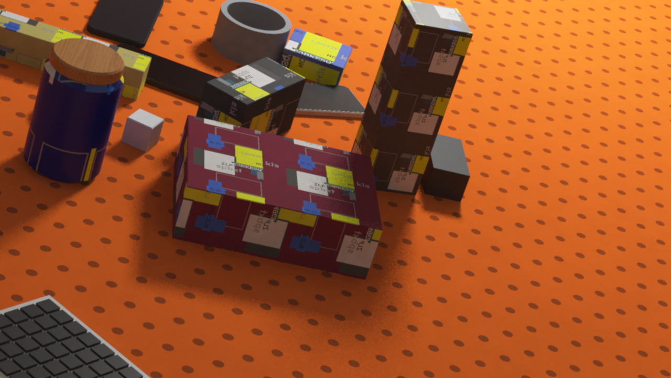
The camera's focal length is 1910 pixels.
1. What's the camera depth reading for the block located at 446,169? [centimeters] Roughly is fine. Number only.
219
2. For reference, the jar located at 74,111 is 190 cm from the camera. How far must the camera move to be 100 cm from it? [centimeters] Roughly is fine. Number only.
90
